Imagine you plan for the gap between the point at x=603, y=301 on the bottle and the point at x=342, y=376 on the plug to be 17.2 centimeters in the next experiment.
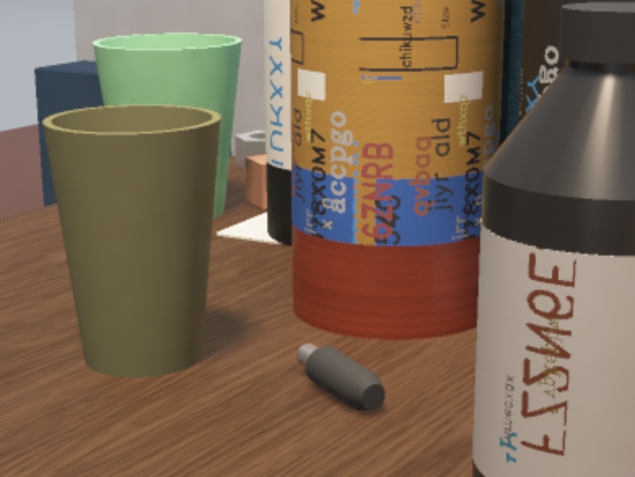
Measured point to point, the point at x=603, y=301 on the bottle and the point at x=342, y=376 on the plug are 14.1 centimeters apart.
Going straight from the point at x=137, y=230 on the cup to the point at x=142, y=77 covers 23.7 centimeters.
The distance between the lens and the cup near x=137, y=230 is 46.2 centimeters.
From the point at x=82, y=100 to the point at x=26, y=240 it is 229.2 centimeters.
